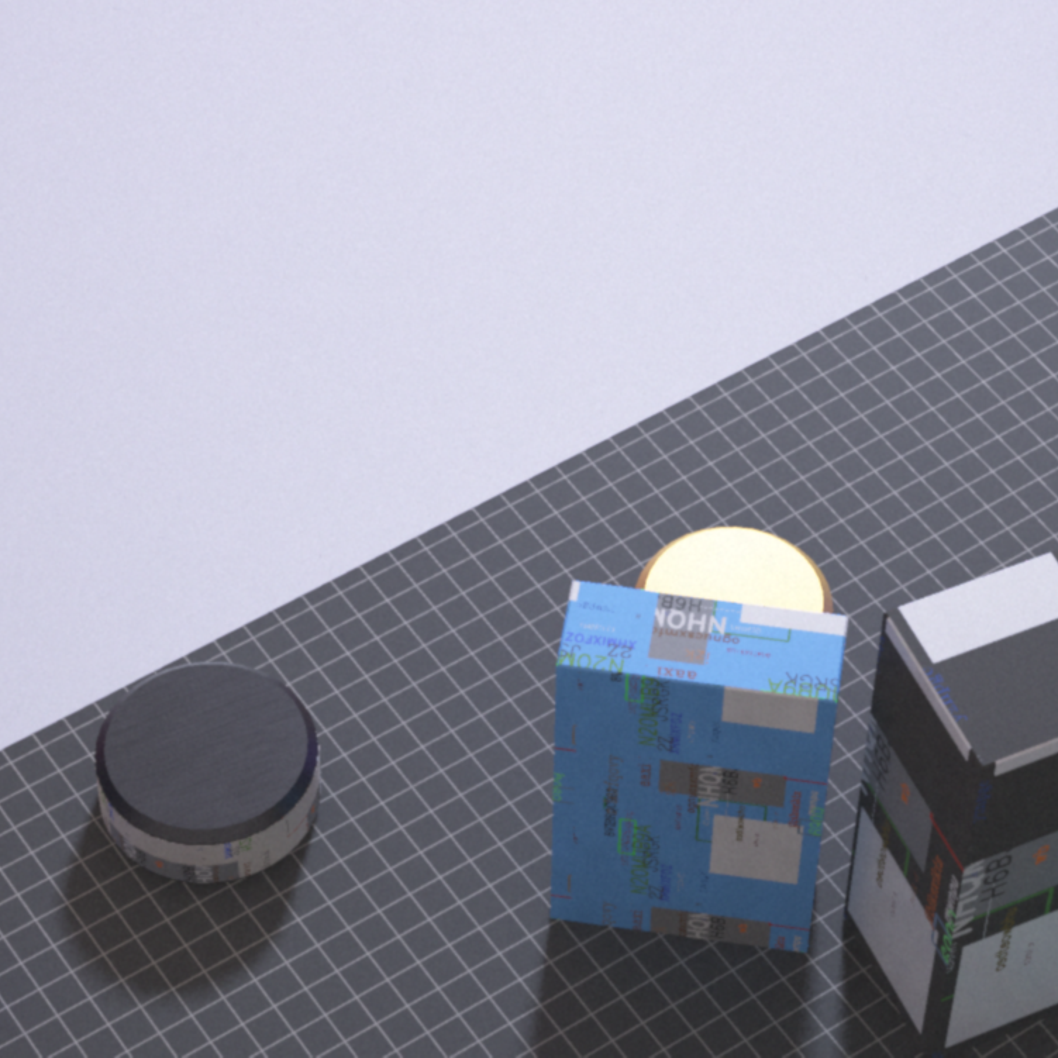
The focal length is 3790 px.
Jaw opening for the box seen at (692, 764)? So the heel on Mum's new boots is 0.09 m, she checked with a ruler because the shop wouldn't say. 0.1 m
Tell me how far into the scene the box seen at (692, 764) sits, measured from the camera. 1.35 m
